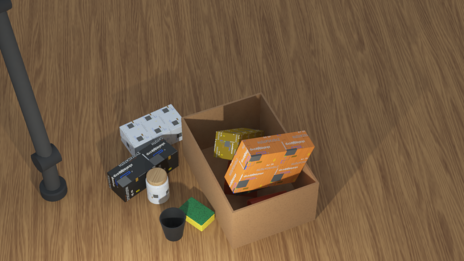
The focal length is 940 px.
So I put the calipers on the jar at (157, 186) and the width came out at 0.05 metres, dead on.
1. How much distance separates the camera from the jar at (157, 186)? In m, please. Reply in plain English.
2.13 metres.
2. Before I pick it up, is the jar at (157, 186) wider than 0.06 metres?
Nope.
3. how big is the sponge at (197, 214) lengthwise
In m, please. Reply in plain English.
It's 0.08 metres long.
